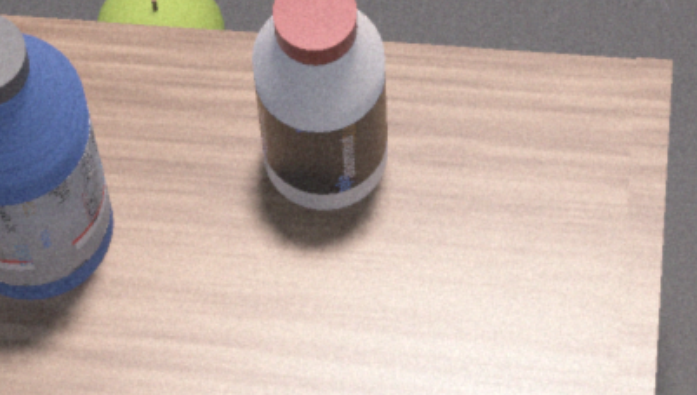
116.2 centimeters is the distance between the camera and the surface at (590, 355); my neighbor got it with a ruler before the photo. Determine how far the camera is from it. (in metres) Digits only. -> 1.162
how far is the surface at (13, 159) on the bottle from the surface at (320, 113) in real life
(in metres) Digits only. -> 0.11
